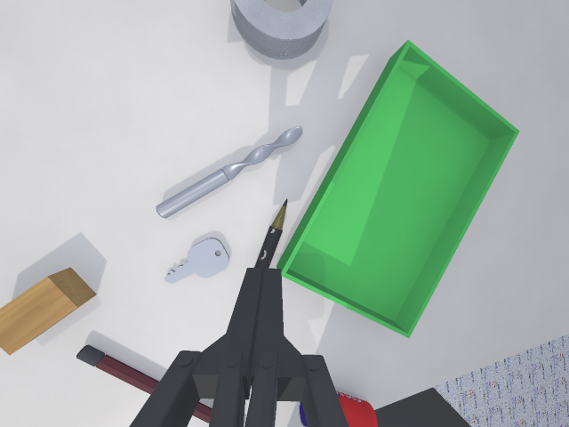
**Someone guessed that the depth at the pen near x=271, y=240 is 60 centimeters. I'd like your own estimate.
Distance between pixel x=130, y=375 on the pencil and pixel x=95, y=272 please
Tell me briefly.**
Straight-line distance, pixel x=130, y=375 on the pencil to pixel x=95, y=272: 6.9 centimeters.

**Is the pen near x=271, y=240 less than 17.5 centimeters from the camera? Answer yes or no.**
yes

